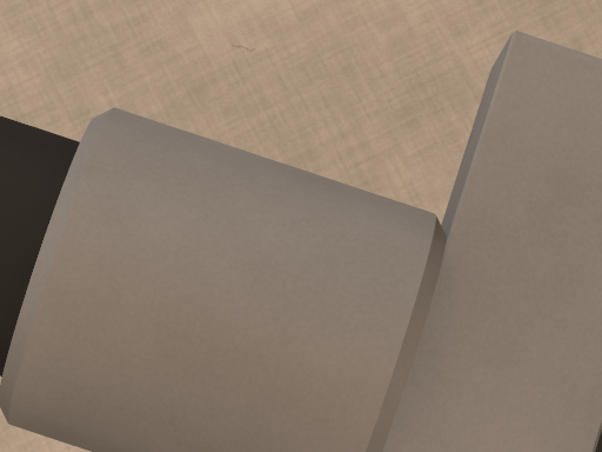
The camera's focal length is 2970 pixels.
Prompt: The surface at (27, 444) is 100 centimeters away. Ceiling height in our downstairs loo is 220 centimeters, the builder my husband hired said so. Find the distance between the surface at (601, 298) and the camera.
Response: The camera is 64.3 centimeters from the surface at (601, 298).

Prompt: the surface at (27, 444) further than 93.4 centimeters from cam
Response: yes

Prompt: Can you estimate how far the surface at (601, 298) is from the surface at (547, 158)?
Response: 3.3 centimeters

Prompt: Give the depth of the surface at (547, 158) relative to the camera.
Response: It's 64.8 centimeters away.

